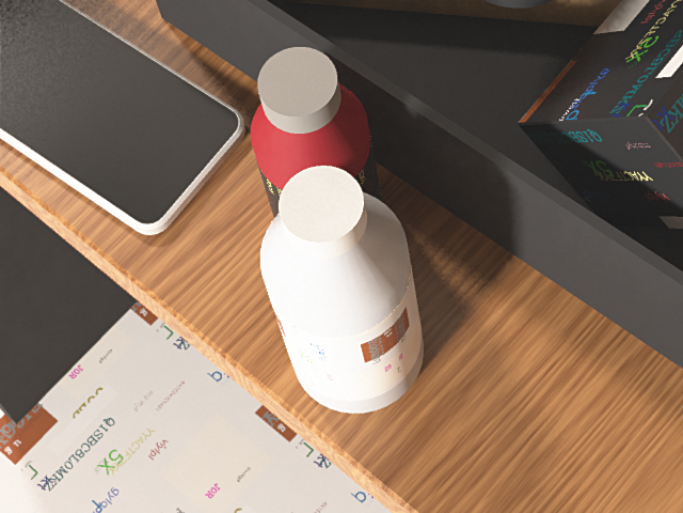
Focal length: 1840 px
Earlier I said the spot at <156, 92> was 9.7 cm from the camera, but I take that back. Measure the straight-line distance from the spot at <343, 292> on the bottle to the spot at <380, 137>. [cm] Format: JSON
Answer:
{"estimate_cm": 13.2}
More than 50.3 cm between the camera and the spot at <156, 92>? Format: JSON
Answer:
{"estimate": true}
